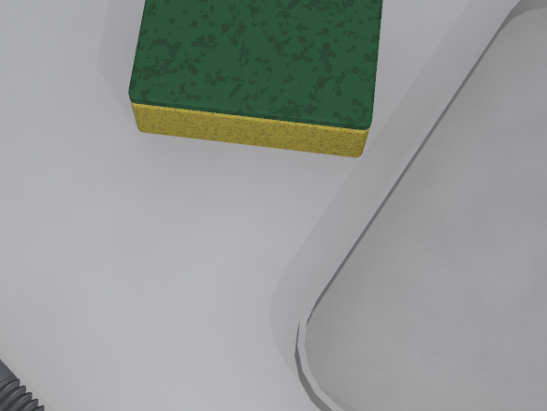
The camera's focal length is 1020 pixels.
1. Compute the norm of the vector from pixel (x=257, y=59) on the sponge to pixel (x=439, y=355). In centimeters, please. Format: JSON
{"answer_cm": 12.6}
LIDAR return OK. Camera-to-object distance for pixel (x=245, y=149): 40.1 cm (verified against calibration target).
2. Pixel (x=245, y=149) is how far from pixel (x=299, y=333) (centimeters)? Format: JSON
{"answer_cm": 8.1}
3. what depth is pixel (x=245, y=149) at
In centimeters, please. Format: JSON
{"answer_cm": 40.1}
